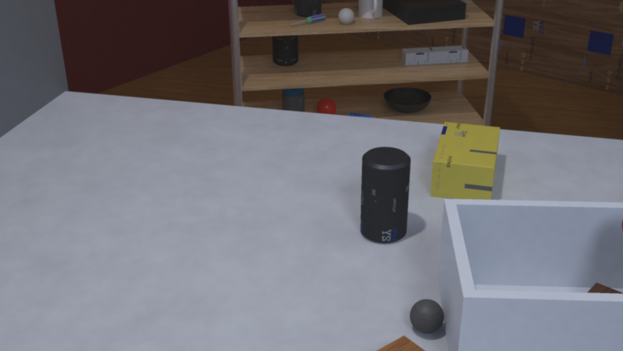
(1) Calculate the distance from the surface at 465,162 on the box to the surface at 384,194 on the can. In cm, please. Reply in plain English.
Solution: The surface at 465,162 on the box and the surface at 384,194 on the can are 18.9 cm apart.
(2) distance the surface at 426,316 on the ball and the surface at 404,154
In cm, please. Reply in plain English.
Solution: Measured point to point, the surface at 426,316 on the ball and the surface at 404,154 are 25.3 cm apart.
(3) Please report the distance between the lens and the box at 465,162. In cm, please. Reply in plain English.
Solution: The depth of the box at 465,162 is 117.1 cm.
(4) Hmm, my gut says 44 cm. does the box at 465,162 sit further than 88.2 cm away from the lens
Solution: yep
